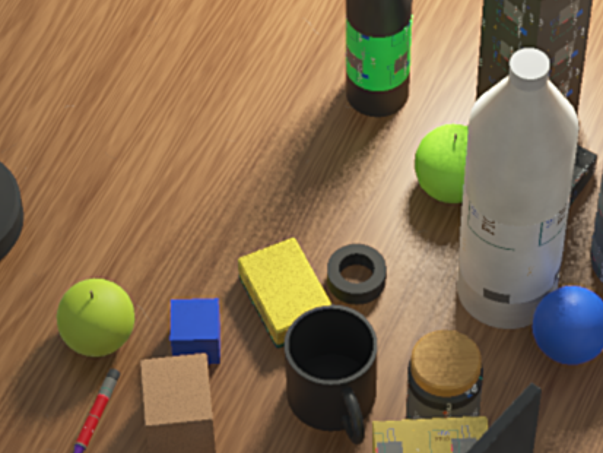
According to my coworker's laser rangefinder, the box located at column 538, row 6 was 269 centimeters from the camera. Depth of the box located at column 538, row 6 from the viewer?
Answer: Based on your figure, 269 centimeters.
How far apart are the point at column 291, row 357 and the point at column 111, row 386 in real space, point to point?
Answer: I get 22 centimeters.
